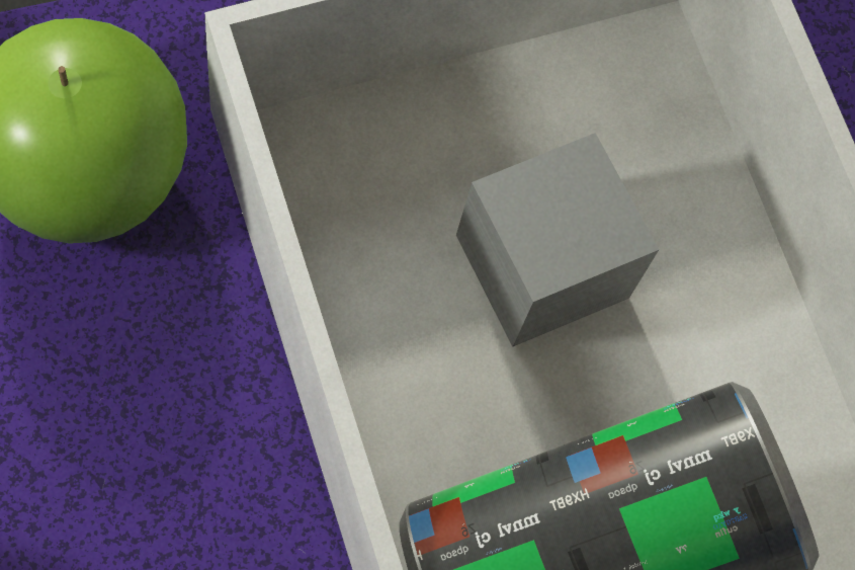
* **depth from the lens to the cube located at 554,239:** 23 inches
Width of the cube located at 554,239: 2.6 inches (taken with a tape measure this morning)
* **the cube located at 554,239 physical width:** 2.6 inches
